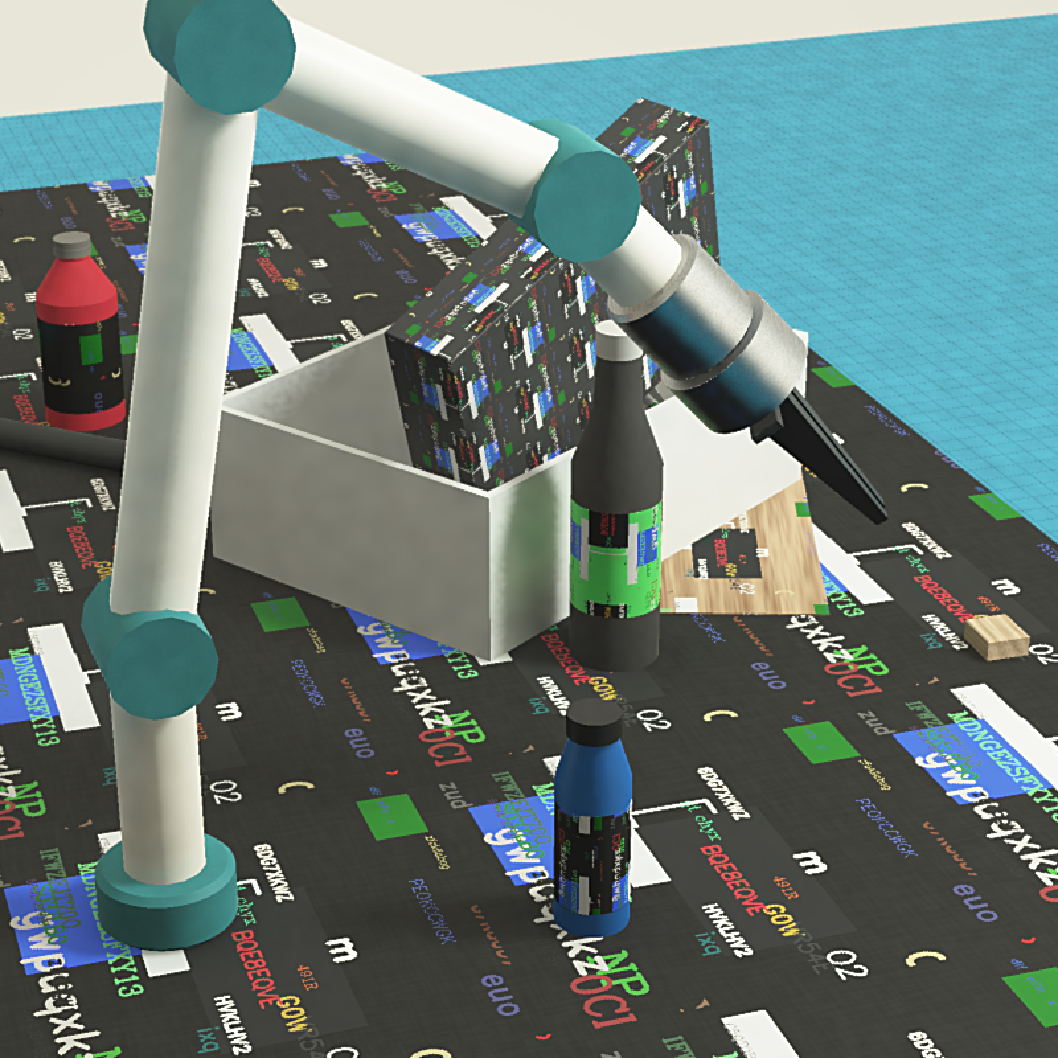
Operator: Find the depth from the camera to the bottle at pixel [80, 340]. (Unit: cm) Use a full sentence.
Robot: The camera is separated from the bottle at pixel [80, 340] by 198 centimeters.
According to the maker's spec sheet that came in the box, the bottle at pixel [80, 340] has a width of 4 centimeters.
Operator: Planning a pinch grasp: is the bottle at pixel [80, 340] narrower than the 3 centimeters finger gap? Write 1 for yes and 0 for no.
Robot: 0
